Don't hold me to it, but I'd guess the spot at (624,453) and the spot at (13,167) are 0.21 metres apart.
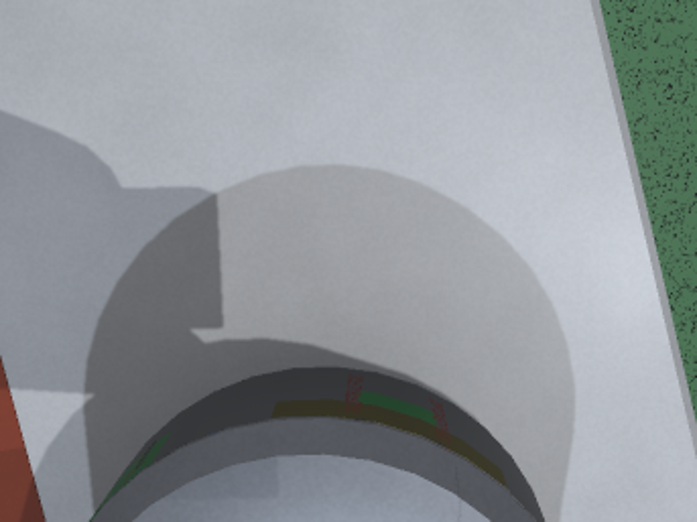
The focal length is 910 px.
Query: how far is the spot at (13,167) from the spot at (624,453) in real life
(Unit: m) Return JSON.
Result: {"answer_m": 0.12}
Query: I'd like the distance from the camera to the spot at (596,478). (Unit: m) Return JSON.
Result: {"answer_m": 0.17}
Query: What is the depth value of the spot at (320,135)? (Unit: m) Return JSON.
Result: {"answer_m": 0.16}
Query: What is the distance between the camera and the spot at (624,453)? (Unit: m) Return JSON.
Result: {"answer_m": 0.17}
